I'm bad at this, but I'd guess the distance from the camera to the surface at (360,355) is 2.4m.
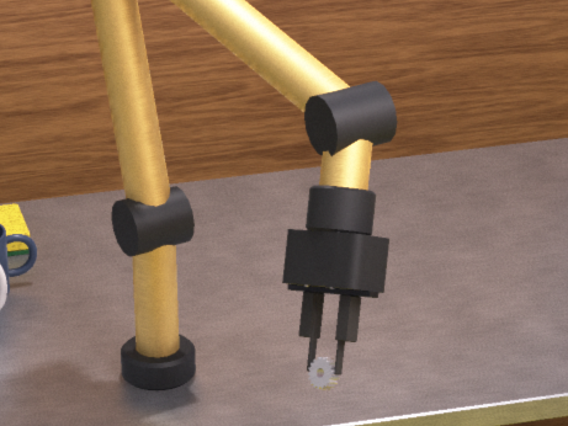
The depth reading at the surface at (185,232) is 2.8m.
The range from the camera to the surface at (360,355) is 3m.
